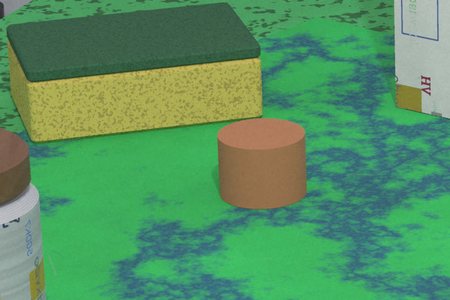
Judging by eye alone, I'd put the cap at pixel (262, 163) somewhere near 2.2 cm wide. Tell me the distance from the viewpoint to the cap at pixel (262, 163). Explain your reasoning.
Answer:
True span ≈ 3.8 cm
Edge pixels: (218, 165), (305, 162)
Apparent span = √((305 - 218)² + (165 - 162)²) = 87 px
Focal length ≈ 2600 px
Depth = focal length · true span / apparent span = 2600 · 3.8 / 87 = 113.6 cm
